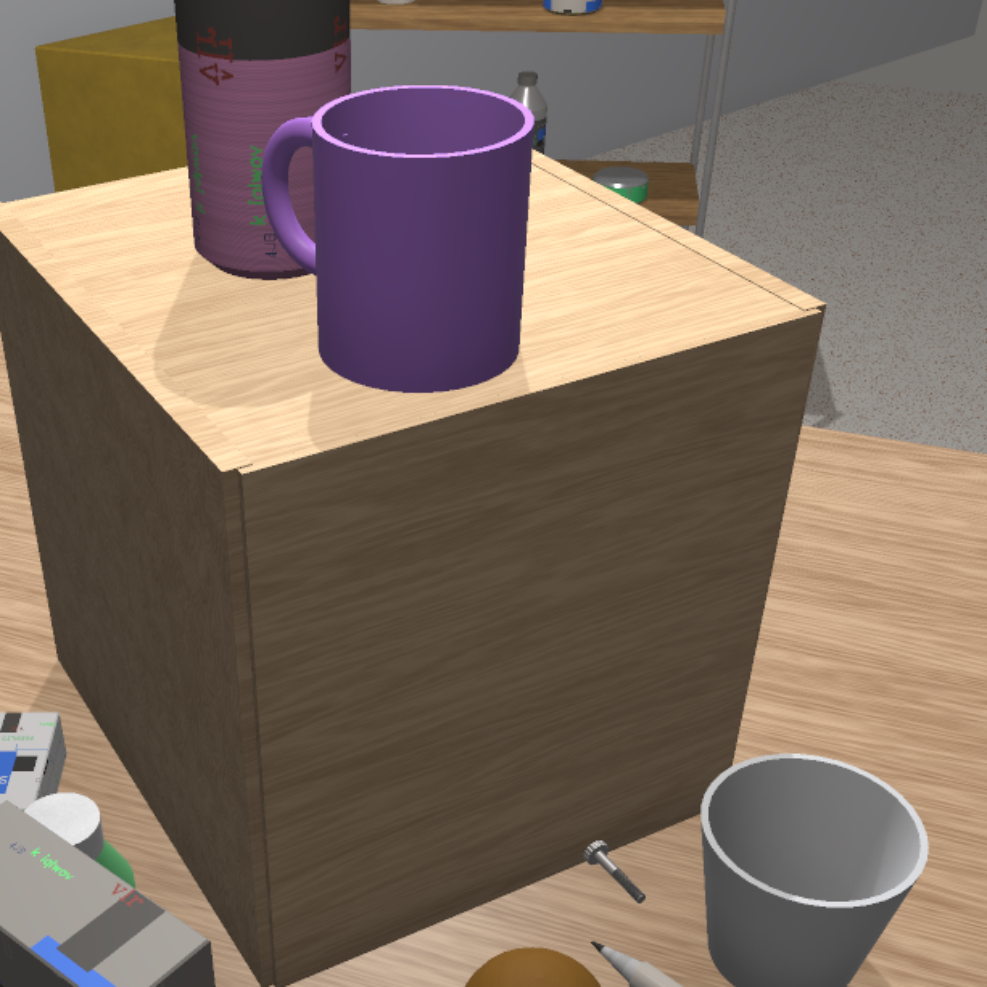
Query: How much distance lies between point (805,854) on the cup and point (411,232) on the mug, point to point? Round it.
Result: Around 33 cm.
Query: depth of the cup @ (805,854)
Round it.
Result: Around 64 cm.
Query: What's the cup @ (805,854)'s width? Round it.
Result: Around 8 cm.
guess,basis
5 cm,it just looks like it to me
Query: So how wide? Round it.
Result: Around 8 cm.
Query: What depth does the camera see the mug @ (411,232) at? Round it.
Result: Around 47 cm.
